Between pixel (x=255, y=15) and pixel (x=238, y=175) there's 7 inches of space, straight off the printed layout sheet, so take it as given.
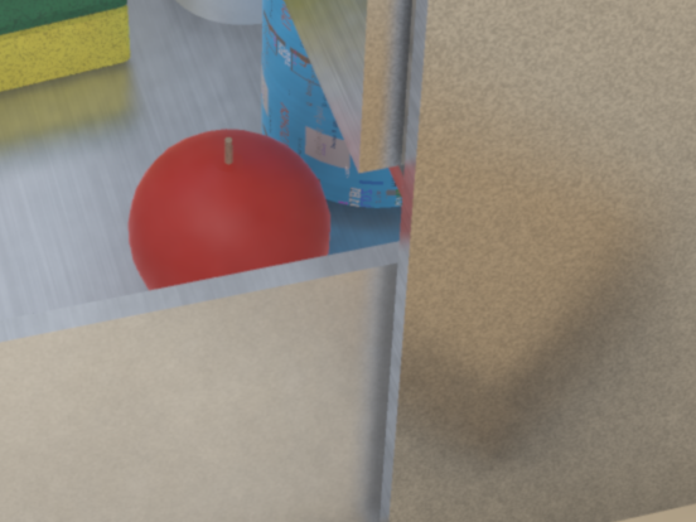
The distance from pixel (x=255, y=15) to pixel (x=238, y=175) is 7 inches.
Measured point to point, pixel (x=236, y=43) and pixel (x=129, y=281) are 5.8 inches apart.
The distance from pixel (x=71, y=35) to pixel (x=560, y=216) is 12.5 inches.
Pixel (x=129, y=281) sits 33.1 inches from the camera.
